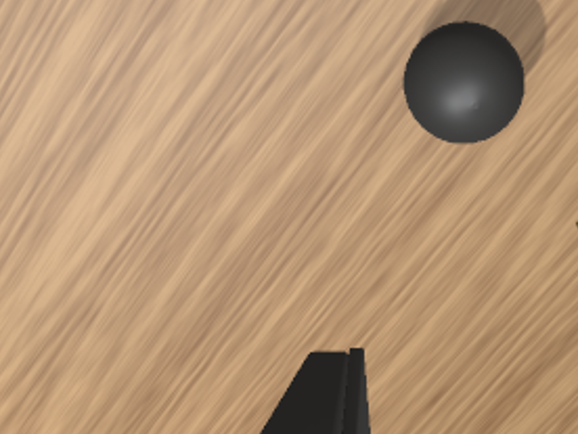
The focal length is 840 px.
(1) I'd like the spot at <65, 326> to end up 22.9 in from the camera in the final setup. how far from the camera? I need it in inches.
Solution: 13.4
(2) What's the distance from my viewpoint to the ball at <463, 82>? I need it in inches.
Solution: 9.8
